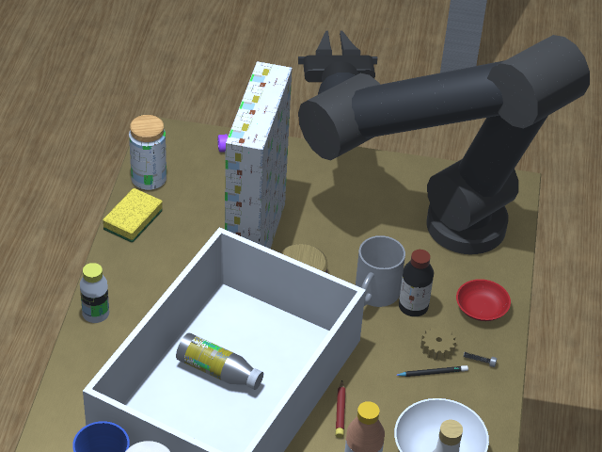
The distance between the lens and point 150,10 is 4.5 meters.
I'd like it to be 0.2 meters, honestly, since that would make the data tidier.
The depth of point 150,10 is 4.5 meters.
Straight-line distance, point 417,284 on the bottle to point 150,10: 2.3 meters.
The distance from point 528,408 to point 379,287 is 1.2 meters.
